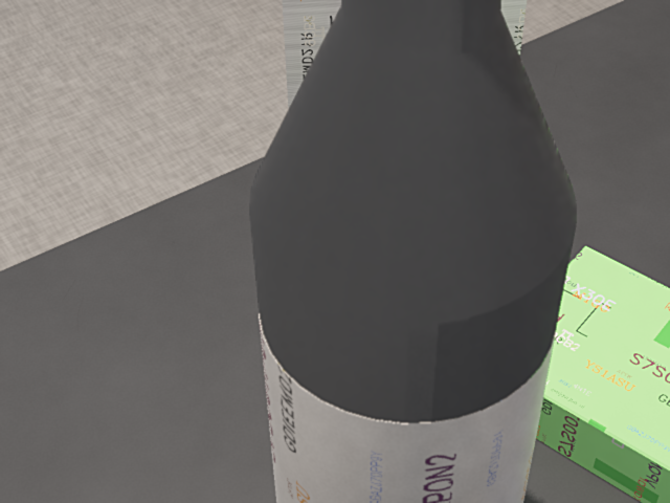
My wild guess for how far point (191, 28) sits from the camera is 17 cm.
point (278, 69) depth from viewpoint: 208 cm
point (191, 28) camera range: 218 cm
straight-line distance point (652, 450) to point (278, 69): 175 cm
